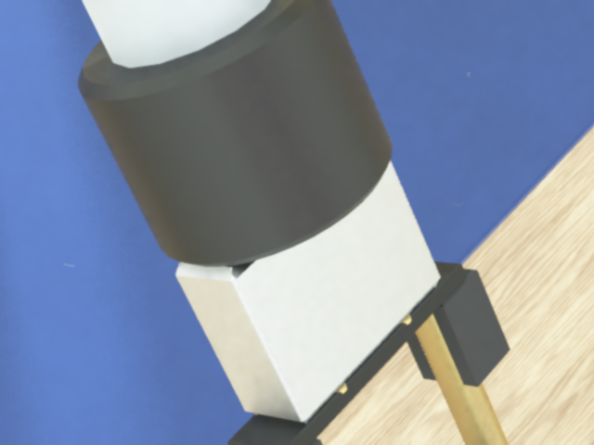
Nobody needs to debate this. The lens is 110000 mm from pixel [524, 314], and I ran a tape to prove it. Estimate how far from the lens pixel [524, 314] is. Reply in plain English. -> That 110000 mm doesn't fit this picture. I'd estimate 1427 mm.
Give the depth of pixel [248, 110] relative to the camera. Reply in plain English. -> The depth is 426 mm.
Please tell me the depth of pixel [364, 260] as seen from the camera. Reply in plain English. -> It's 486 mm away.
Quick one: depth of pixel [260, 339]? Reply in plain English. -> I'd estimate 459 mm.
